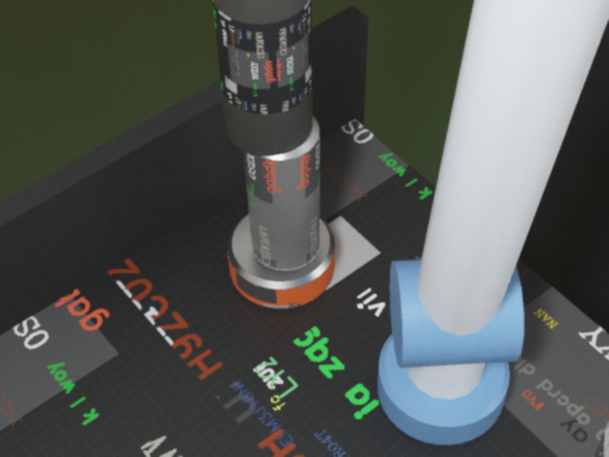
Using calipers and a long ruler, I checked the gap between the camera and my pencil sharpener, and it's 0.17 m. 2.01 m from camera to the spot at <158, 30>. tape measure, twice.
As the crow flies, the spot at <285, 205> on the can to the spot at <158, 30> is 1.367 m.
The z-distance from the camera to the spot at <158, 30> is 2.01 m.
